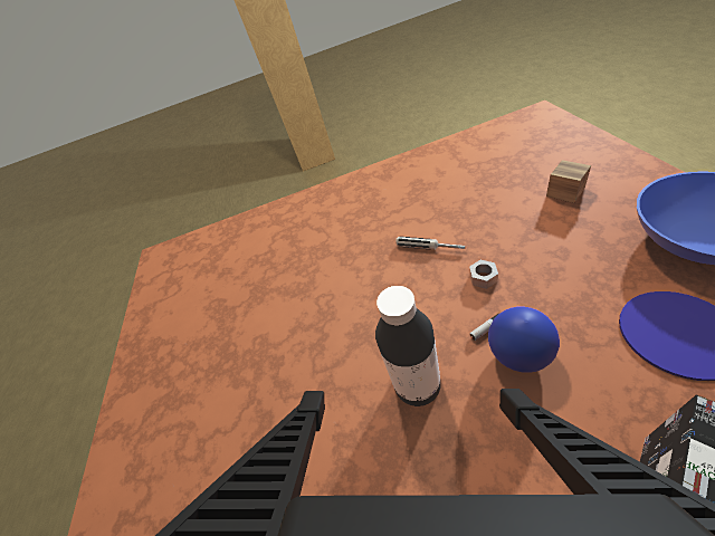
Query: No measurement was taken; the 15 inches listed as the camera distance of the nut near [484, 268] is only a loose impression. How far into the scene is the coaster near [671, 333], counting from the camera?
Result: 14.1 inches
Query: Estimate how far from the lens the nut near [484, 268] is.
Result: 18.3 inches
